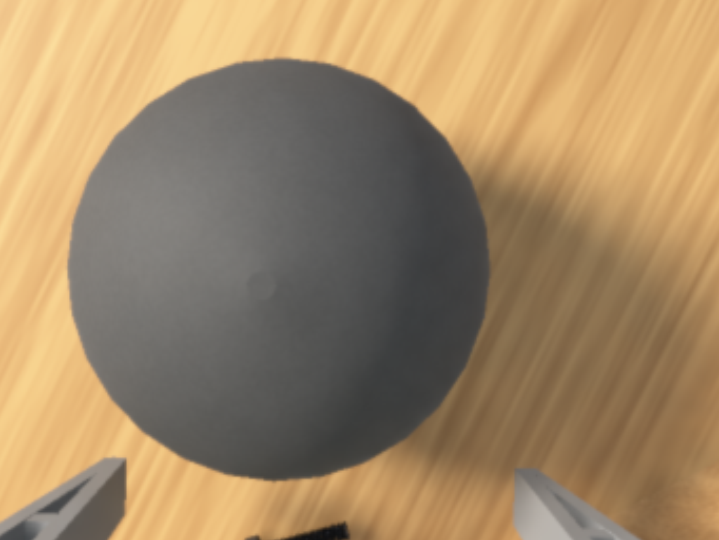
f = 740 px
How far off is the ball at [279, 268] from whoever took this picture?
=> 8.9cm.
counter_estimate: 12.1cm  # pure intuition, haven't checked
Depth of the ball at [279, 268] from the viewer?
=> 8.9cm.
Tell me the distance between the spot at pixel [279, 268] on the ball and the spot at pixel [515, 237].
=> 8cm.
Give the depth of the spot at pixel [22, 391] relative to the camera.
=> 15.6cm.
